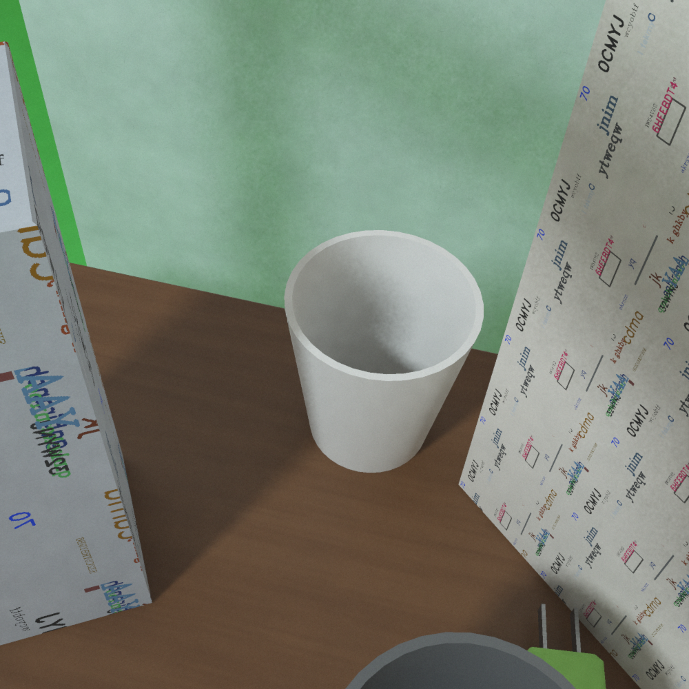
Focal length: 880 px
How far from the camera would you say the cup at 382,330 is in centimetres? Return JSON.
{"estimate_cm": 39.7}
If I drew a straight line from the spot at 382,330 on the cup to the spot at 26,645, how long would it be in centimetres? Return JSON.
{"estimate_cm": 19.3}
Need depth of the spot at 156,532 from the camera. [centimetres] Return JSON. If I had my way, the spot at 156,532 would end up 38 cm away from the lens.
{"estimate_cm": 36.6}
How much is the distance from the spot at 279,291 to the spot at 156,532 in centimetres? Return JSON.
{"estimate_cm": 61.2}
